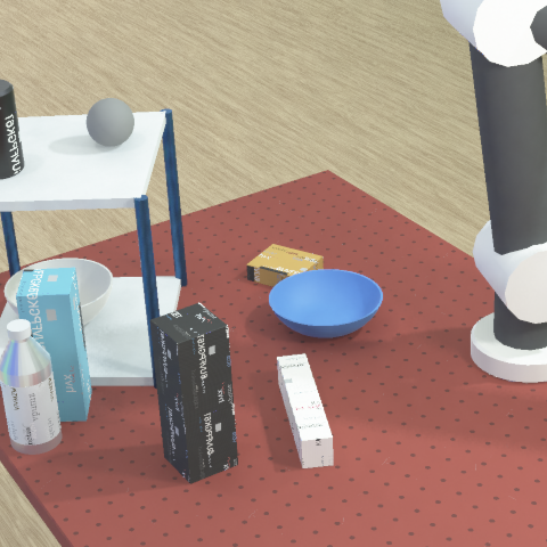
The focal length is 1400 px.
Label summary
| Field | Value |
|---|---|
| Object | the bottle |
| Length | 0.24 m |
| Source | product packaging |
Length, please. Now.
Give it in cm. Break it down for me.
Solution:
True span = 24.0 cm (from the question)
There's nothing to calculate: the length is 24.0 cm.
